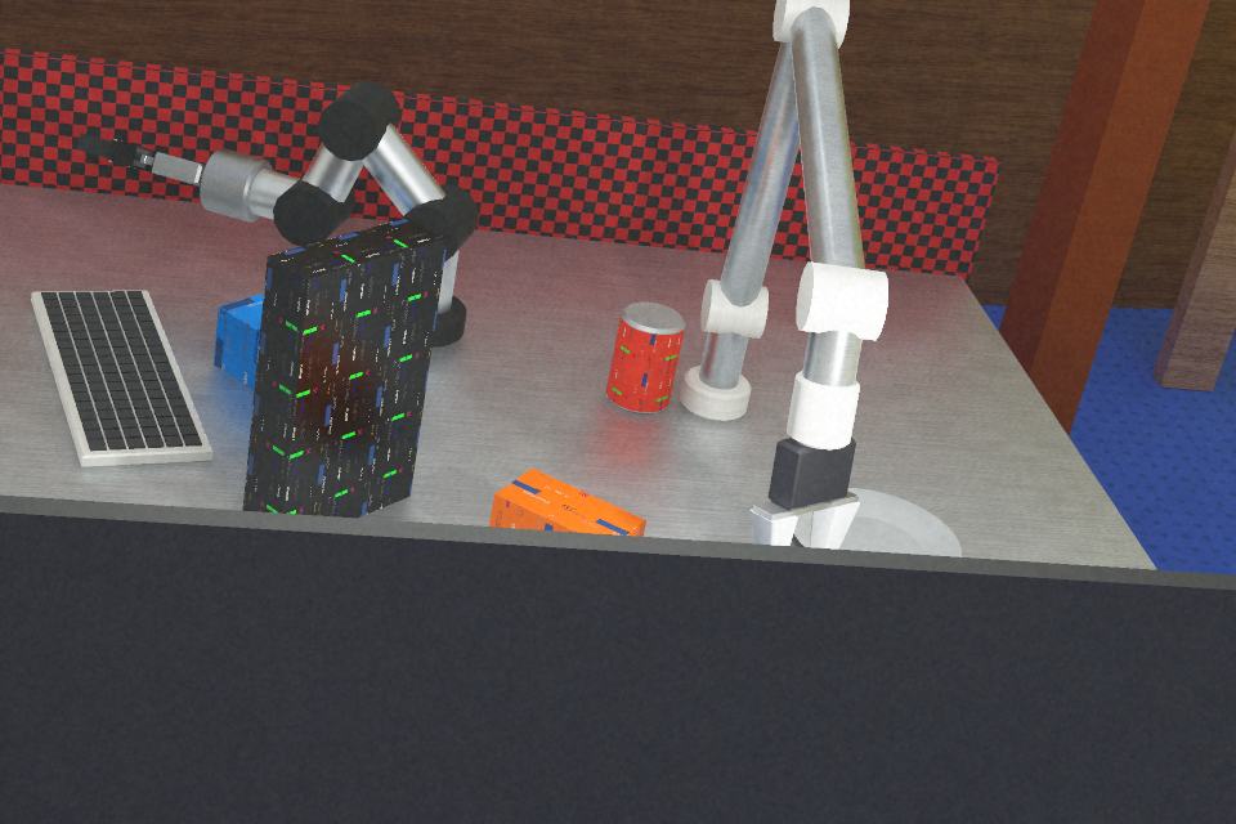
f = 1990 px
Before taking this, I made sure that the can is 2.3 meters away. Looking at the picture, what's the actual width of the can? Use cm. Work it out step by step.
Distance = 230.0 cm (as stated)
Opposite edges: (614, 352), (676, 364)
Apparent size = √((676 − 614)² + (364 − 352)²) = 63 px
Physical size = distance × apparent size ÷ focal length = 230.0 × 63 ÷ 1990 = 7.3 cm
